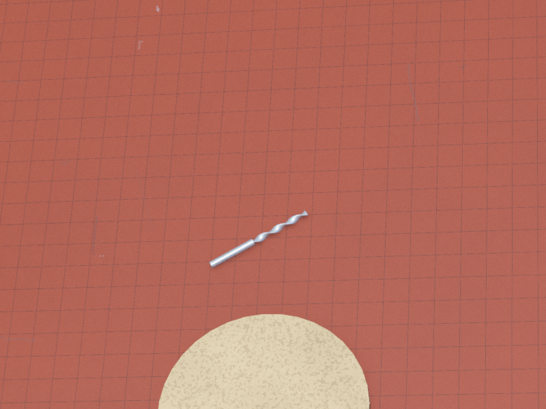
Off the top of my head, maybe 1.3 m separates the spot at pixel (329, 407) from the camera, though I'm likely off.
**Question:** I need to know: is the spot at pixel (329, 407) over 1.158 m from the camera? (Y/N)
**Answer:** N

